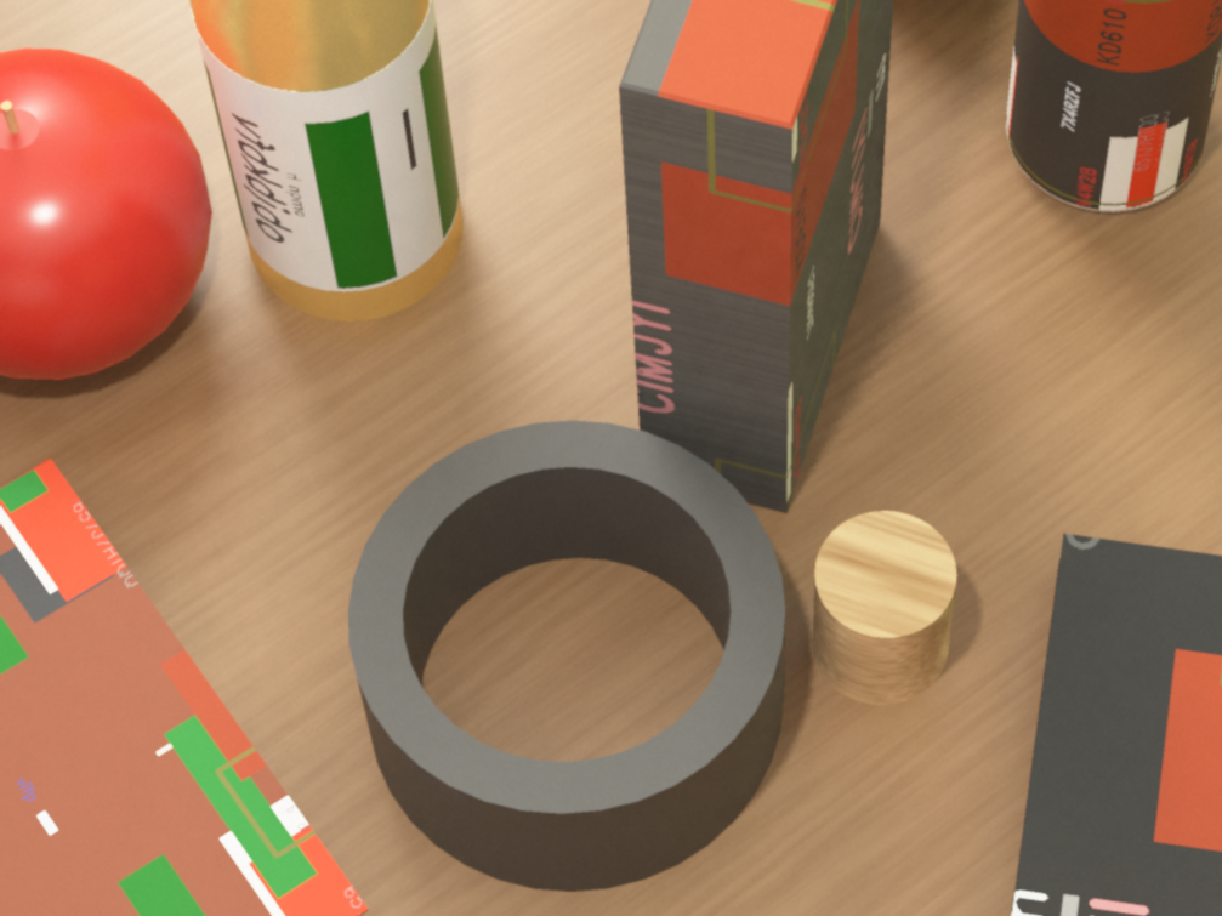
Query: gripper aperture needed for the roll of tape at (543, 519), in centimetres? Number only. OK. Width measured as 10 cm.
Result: 10
